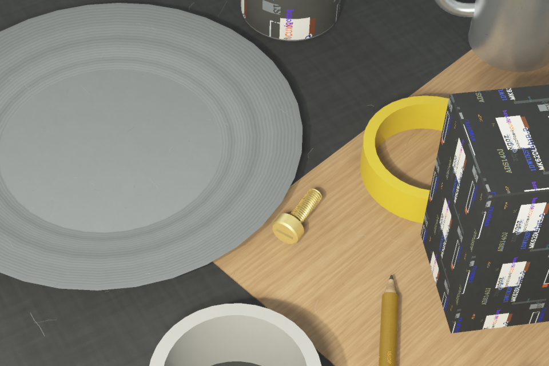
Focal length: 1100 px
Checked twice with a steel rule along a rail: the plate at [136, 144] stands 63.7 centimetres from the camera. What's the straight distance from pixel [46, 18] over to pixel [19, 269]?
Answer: 19.2 centimetres
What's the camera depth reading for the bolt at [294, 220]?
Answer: 58.8 centimetres
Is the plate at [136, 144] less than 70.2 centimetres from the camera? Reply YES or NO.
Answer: YES
